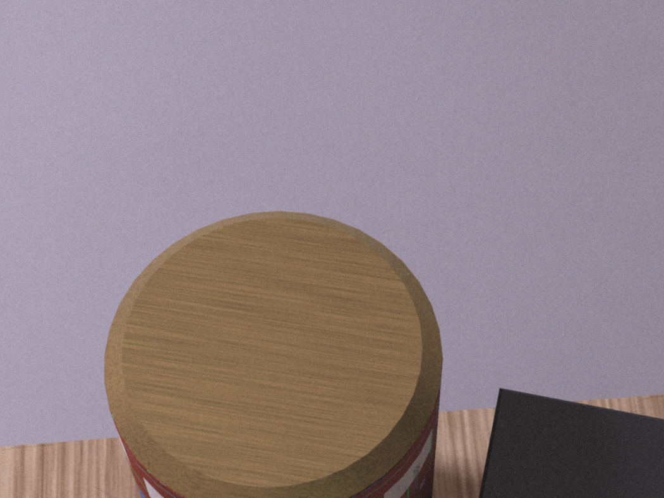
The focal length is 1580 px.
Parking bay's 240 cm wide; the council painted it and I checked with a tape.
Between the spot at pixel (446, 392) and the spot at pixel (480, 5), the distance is 14 cm.
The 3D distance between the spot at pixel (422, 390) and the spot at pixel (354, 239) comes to 4 cm.
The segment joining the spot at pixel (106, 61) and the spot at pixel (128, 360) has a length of 21 cm.
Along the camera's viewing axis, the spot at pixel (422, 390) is 30 cm out.
